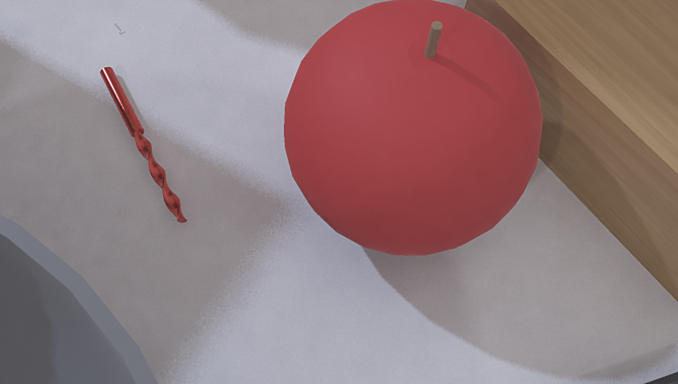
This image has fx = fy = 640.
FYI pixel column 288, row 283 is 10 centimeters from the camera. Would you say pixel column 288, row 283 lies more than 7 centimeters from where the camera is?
yes
